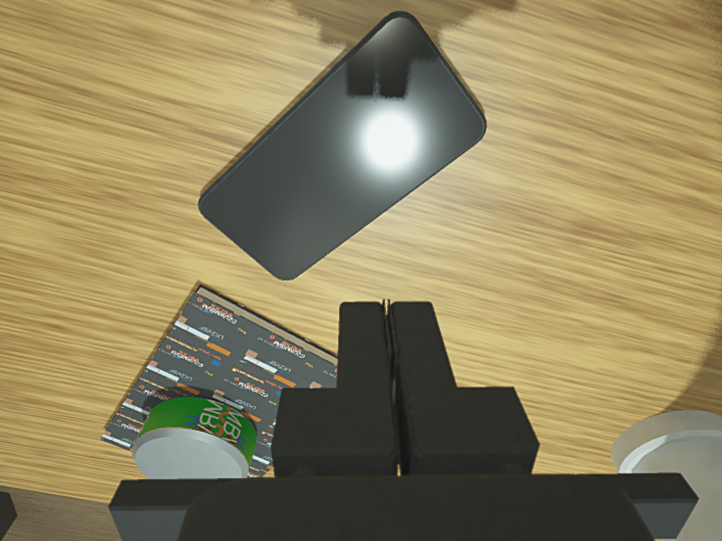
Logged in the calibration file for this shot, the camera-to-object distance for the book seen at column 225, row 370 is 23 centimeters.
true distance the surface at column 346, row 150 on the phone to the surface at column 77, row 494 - 33 centimeters
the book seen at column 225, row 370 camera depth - 23 centimeters
